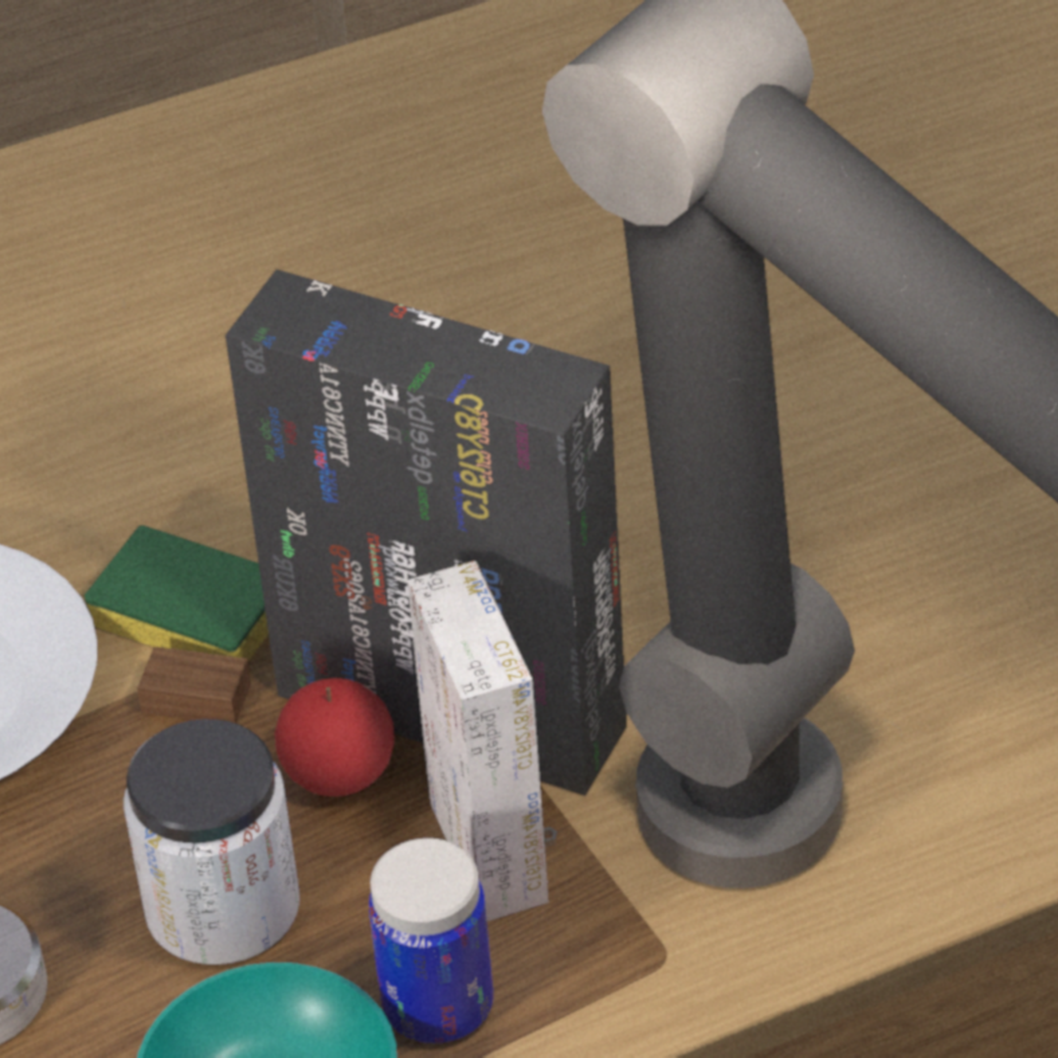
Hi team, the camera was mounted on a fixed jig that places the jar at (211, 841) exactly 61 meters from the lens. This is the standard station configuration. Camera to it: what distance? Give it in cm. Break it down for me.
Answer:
61 meters can't be right, so I'll go by the picture.
True size ≈ 8.4 cm
Edges: (134, 852), (289, 829)
Size in the image = √((289 − 134)² + (852 − 829)²) = 157 px
Focal length ≈ 3700 px
Depth = focal length × true size / size in the image = 3700 × 8.4 / 157 = 198.0 cm
